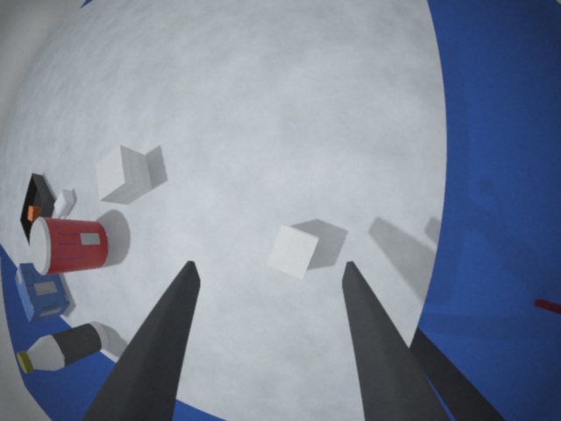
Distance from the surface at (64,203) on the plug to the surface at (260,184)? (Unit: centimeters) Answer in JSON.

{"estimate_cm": 35.2}

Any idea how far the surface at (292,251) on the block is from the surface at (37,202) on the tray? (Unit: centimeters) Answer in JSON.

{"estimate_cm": 59}

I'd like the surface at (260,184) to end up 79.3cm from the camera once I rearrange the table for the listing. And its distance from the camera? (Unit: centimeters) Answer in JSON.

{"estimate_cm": 25.4}

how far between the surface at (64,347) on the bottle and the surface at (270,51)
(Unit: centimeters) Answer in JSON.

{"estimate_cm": 50.3}

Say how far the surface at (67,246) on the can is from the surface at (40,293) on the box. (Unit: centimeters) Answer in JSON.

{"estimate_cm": 19.6}

